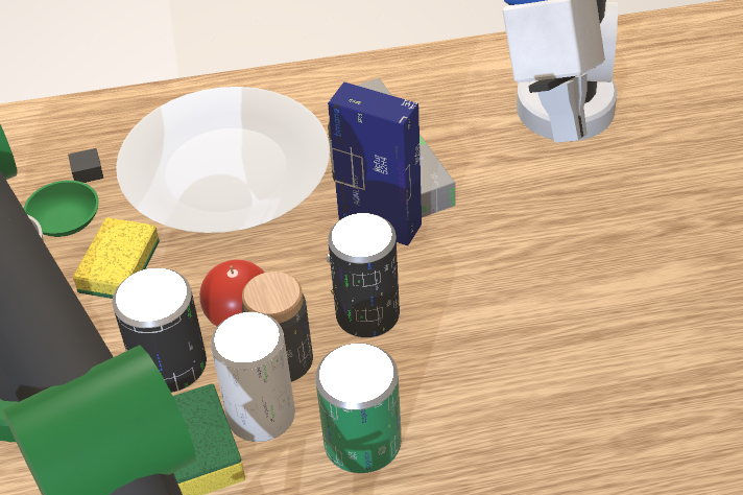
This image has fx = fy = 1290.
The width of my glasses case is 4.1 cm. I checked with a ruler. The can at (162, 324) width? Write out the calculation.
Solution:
Depth ~ 122.2 cm
Edges: (123, 339), (197, 321)
Size in pixels = sqrt((197 - 123)**2 + (339 - 321)**2) = 76 px
Real size = depth * size in pixels / focal length = 122.2 * 76 / 1290 = 7.2 cm
